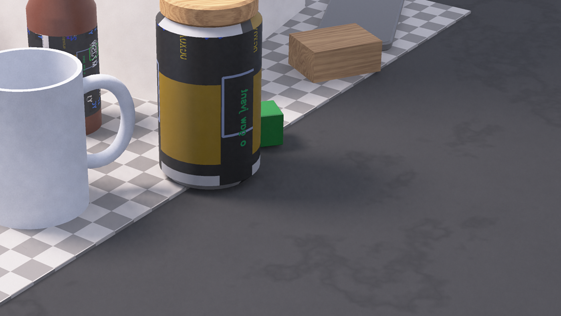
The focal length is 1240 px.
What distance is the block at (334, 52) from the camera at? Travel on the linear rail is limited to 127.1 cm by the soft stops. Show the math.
Physical span ~ 8.1 cm
Edge pixels: (288, 60), (382, 45)
Apparent span = sqrt((382 - 288)**2 + (60 - 45)**2) = 95 px
Depth = focal length * physical span / apparent span = 1240 * 8.1 / 95 = 105.7 cm
